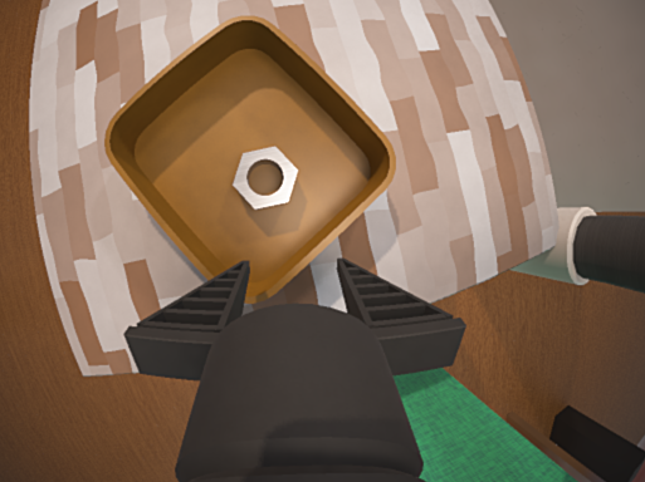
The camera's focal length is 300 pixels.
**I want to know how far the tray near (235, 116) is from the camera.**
Around 8.1 in.

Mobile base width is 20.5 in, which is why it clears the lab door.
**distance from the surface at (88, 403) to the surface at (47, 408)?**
That's roughly 12 in.

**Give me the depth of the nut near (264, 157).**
It's 7.6 in away.

